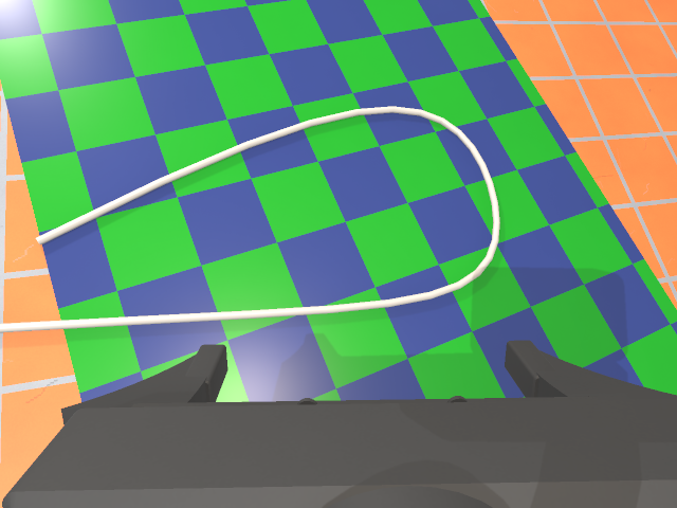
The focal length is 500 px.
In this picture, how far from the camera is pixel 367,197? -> Approximately 29 centimetres.
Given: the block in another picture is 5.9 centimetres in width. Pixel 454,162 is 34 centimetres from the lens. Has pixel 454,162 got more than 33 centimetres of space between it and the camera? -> yes
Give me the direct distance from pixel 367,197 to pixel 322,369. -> I get 11 centimetres.
